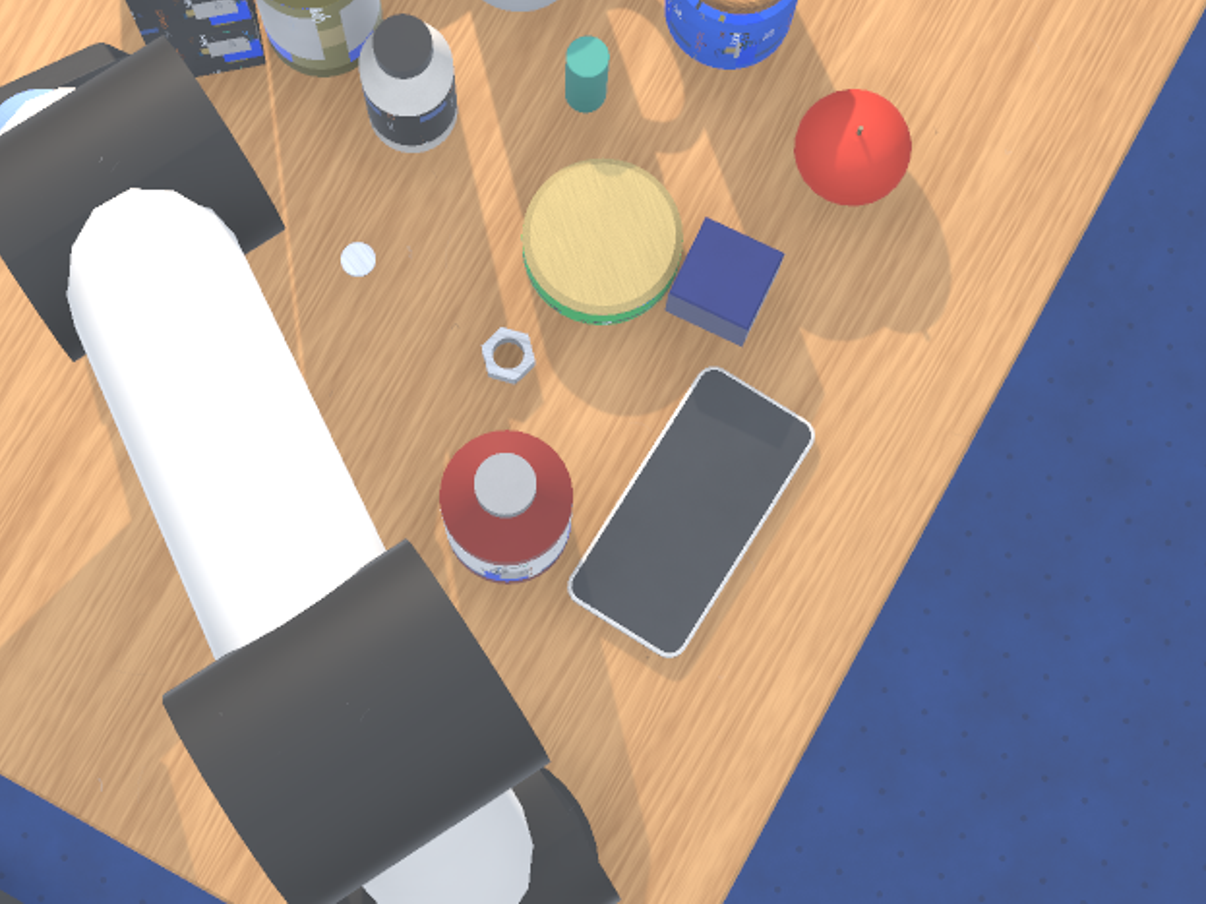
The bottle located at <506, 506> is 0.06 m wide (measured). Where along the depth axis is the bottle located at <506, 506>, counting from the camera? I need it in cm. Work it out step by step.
Actual span ≈ 6.0 cm (from the question)
Edge pixels: (440, 507), (572, 507)
Span in pixels = 572 - 440 = 132 px
Focal length ≈ 2780 px
Depth = focal length · actual span / span in pixels = 2780 · 6.0 / 132 = 126.4 cm
